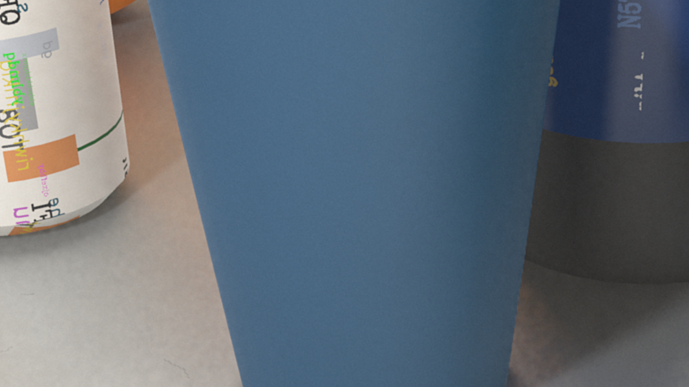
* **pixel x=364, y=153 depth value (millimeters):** 264
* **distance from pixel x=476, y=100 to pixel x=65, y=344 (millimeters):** 140
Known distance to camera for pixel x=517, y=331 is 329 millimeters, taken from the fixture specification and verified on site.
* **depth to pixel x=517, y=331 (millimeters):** 329
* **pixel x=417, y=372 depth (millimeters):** 280
